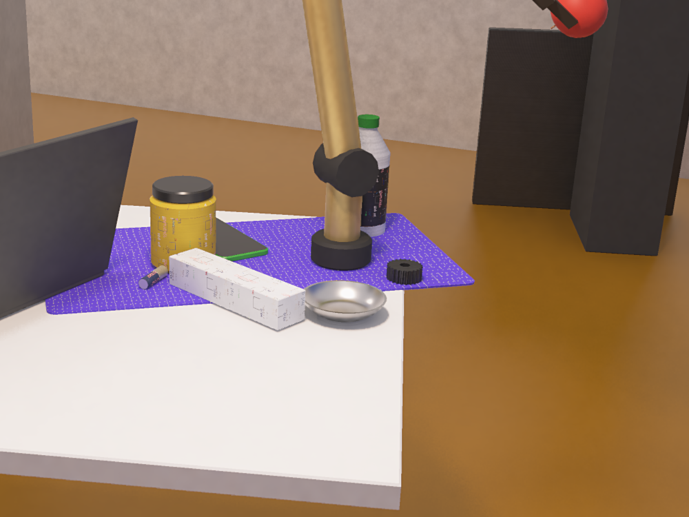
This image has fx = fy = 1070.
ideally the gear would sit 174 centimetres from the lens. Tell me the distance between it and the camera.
It's roughly 133 centimetres from the lens.
